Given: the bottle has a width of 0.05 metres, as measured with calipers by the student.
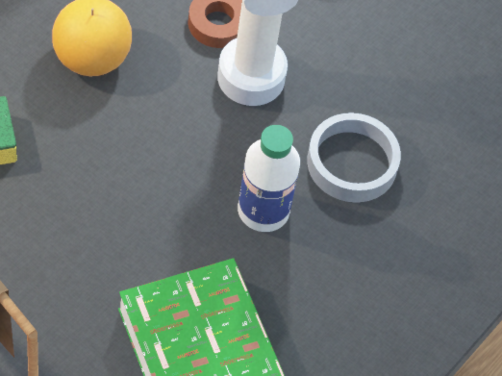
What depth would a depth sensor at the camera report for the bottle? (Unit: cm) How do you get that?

Actual size = 5.0 cm (as stated)
Edge pixels: (243, 173), (295, 183)
Size in pixels = √((295 − 243)² + (183 − 173)²) = 53 px
Focal length ≈ 1770 px
Distance = focal length × actual size ÷ size in pixels = 1770 × 5.0 ÷ 53 = 167.0 cm
